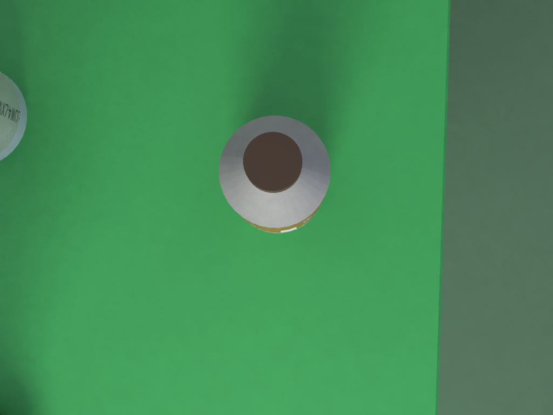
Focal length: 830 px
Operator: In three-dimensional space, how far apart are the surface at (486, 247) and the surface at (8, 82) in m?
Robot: 0.79 metres
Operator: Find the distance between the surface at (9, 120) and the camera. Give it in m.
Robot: 0.54 metres
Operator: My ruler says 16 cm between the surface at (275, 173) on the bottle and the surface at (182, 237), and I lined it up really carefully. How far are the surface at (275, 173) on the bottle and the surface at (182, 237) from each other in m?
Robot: 0.16 metres
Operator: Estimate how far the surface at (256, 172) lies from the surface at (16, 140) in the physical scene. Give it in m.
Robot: 0.218 metres
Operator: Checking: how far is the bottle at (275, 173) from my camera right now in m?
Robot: 0.407 metres
